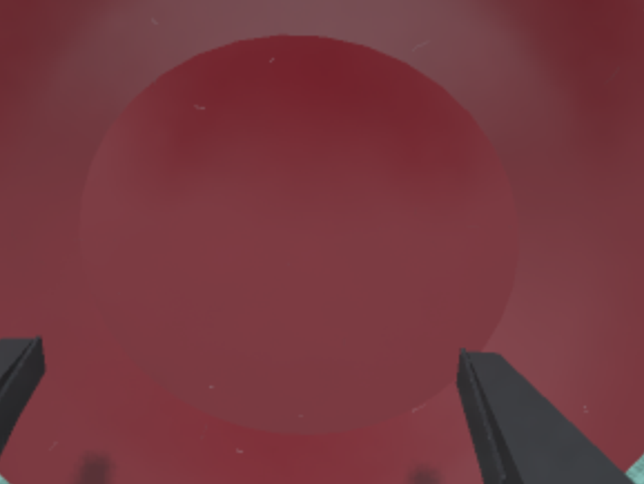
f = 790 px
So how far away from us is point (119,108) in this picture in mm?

168 mm

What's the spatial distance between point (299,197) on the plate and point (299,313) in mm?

30 mm

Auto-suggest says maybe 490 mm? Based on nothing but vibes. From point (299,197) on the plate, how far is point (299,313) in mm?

30 mm

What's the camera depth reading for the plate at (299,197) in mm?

176 mm

